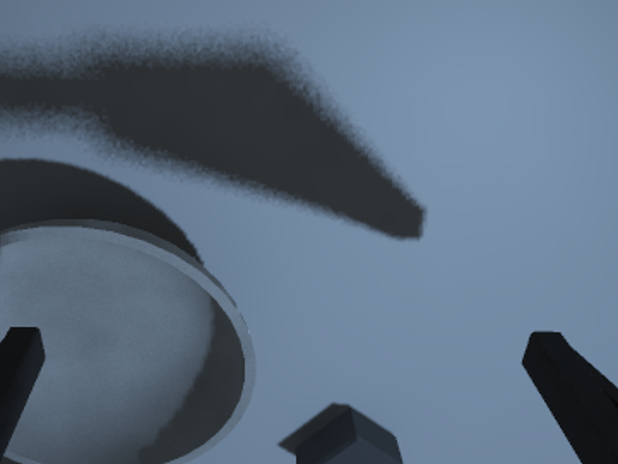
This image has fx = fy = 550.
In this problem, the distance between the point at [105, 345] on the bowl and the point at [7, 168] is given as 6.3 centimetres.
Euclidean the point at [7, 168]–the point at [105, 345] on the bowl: 6.3 centimetres
